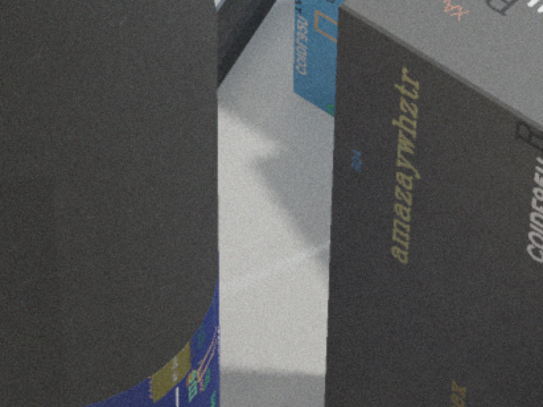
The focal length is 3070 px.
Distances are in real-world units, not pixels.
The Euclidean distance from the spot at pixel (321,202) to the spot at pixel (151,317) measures 26 cm.
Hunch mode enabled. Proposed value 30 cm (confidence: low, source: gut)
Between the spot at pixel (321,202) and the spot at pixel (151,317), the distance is 26 cm.
